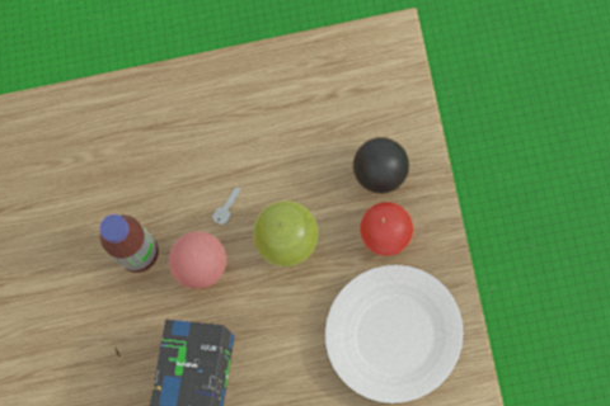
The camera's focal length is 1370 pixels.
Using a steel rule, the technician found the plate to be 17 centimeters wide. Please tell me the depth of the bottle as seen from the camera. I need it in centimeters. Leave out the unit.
171
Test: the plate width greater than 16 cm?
Yep
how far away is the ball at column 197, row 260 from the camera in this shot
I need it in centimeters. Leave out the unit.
172
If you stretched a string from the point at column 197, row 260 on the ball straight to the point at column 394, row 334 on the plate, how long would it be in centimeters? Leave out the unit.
26
